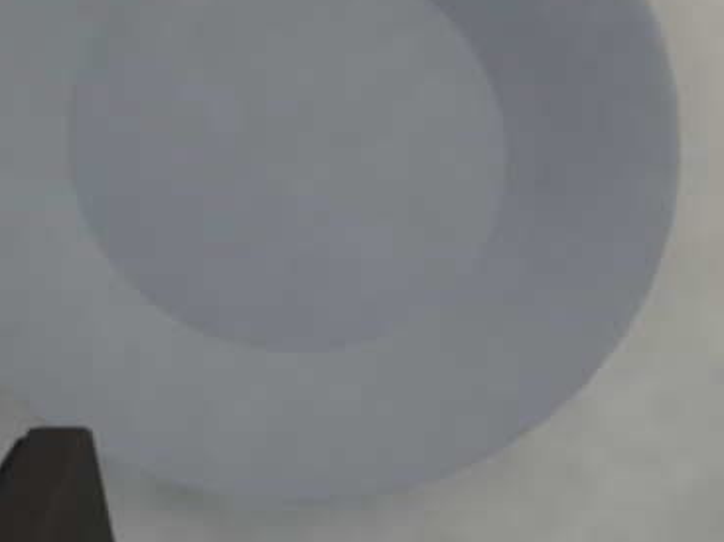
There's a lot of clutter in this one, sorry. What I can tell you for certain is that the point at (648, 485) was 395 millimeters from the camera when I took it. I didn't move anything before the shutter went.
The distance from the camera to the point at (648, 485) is 395 millimeters.
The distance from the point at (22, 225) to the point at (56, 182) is 17 millimeters.
